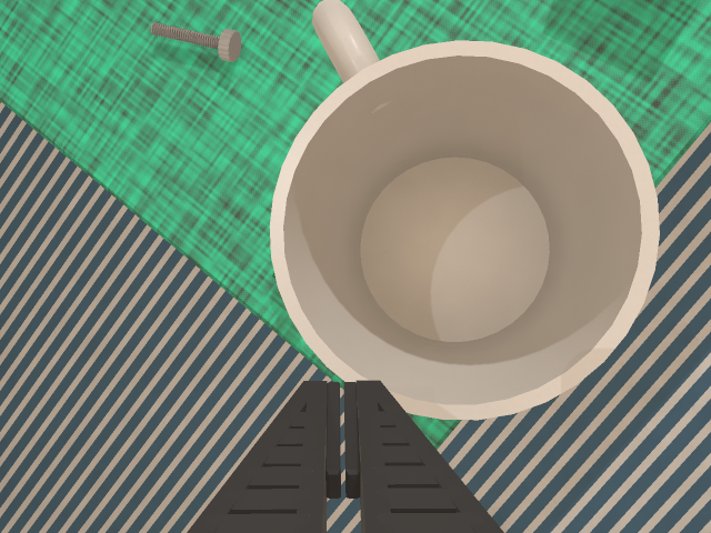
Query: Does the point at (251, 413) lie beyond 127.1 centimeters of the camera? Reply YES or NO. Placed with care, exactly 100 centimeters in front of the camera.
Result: NO
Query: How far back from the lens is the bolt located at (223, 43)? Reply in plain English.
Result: The distance from the camera to the bolt located at (223, 43) is 22 centimeters.
